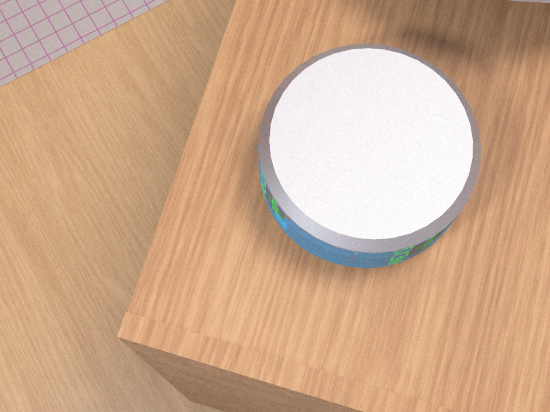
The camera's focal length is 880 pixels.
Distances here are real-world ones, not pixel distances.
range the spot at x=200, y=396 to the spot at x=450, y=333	10.9 inches
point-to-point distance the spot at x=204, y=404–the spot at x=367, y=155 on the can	15.3 inches
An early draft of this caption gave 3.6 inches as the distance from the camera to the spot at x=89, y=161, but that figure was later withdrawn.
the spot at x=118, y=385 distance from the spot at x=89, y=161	7.5 inches
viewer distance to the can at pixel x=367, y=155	12.9 inches
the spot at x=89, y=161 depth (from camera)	29.2 inches
